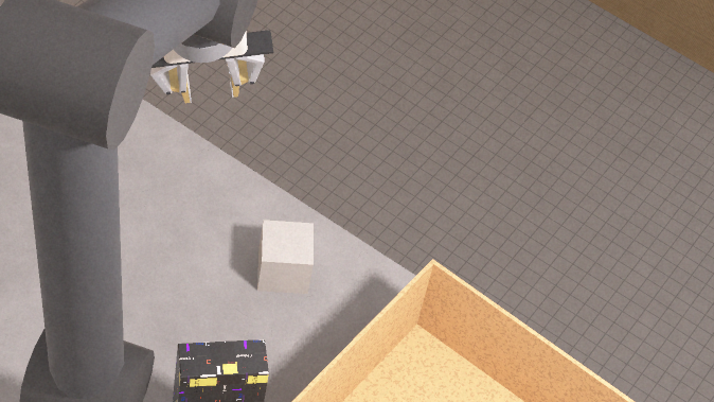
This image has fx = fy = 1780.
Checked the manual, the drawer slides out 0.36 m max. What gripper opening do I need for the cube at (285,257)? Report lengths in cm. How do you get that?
Depth: about 196.6 cm
Endpoints: (258, 255), (312, 258)
Size in pixels = sqrt((312 - 258)^2 + (258 - 255)^2) = 54 px
Actual size = depth * size in pixels / focal length = 196.6 * 54 / 1780 = 6.0 cm
